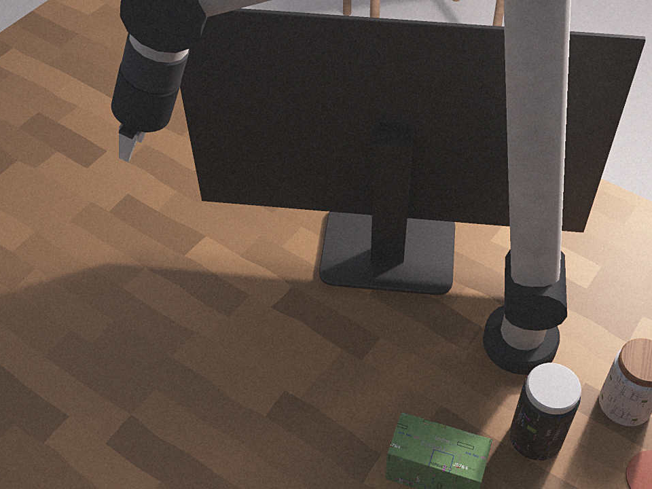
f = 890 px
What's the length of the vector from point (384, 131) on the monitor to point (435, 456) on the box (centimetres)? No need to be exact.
Around 46 cm, point to point.
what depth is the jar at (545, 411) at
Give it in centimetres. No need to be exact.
Roughly 115 cm.
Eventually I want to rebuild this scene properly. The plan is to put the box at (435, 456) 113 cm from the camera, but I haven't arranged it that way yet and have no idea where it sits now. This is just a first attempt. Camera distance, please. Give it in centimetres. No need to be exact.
That's 118 cm.
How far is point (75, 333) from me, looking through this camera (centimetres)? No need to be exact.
Its depth is about 141 cm.
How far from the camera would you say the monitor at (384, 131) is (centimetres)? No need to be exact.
It's roughly 128 cm from the lens.
